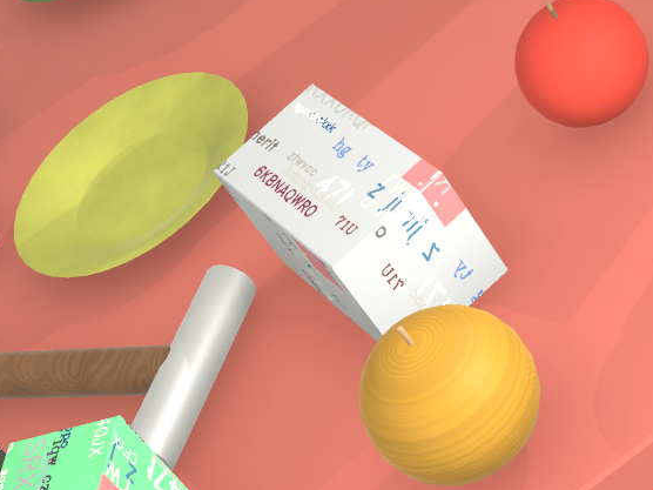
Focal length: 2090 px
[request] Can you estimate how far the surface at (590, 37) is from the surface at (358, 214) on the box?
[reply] about 14.1 centimeters
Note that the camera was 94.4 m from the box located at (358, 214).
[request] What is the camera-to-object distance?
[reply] It looks closer to 94.4 centimeters, so I'd double-check that 94.4 m.
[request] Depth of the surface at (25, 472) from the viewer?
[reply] about 93.3 centimeters
